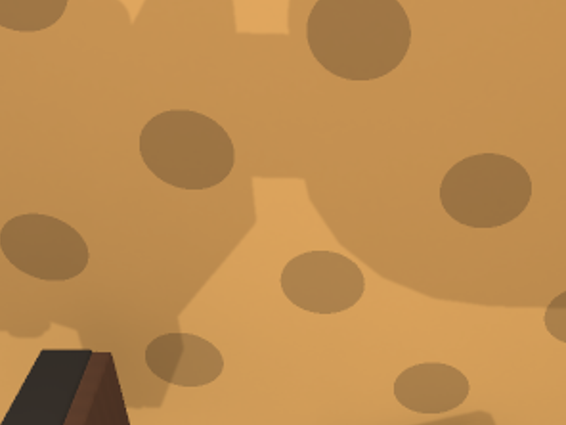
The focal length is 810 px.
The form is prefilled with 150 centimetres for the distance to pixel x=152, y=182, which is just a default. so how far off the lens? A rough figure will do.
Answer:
Close to 10 centimetres.
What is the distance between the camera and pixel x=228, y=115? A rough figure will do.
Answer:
9 centimetres, roughly.
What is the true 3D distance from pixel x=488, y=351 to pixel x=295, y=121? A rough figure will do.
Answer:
Around 4 centimetres, point to point.
